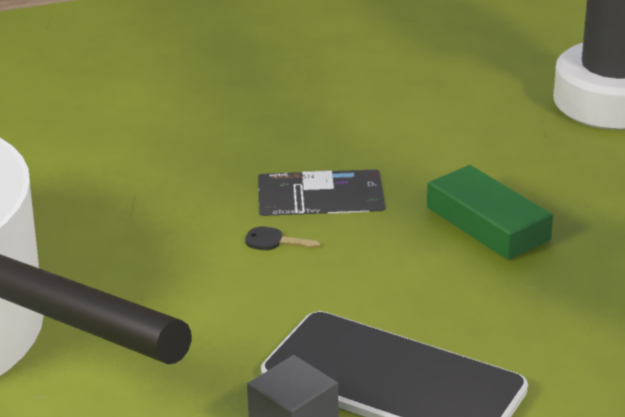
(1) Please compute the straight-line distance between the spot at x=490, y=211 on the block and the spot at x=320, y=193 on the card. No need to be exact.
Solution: Around 13cm, point to point.
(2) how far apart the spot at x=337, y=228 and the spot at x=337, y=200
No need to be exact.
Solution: They're about 3cm apart.
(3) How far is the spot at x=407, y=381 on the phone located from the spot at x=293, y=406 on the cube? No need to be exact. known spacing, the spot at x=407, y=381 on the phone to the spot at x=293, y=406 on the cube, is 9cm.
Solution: It comes to 9cm.
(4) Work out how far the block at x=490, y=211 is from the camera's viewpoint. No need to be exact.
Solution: It's 101cm away.
